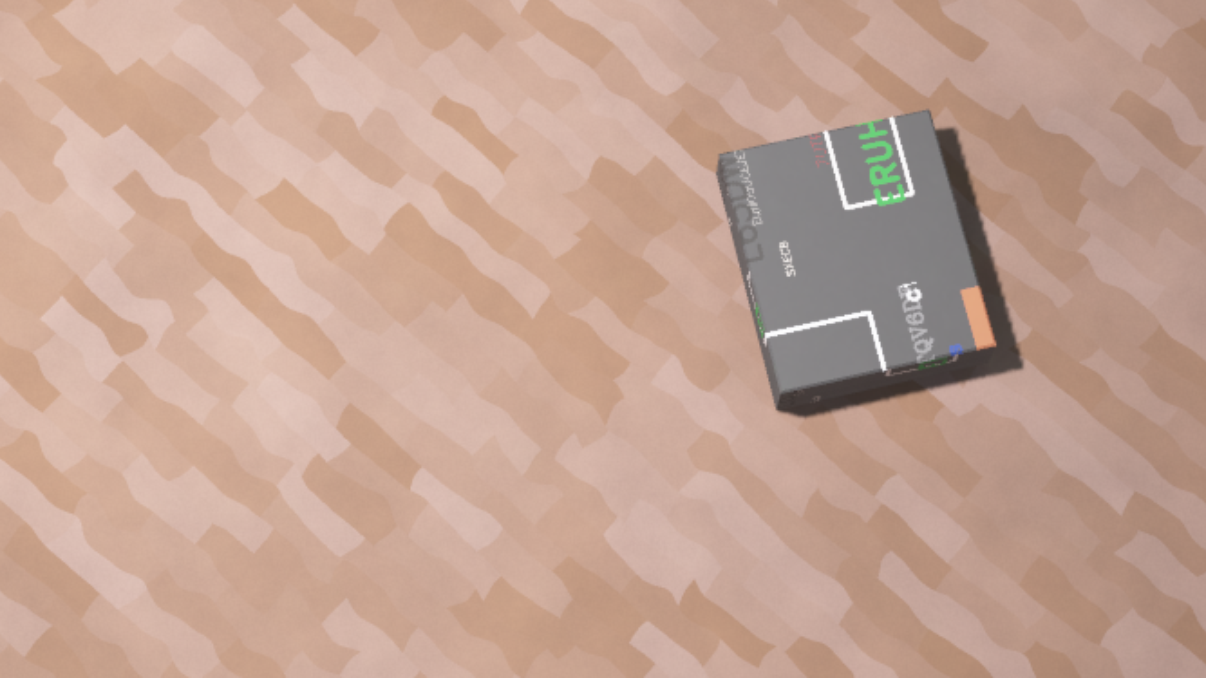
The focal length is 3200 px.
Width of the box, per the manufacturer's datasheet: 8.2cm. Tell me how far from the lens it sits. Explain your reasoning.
Actual size ≈ 8.2 cm (given)
Edge pixels: (746, 285), (963, 231)
Size in the image = √((963 - 746)² + (285 - 231)²) = 224 px
Distance from the camera = focal length × actual size / size in the image = 3200 × 8.2 / 224 = 117.1 cm
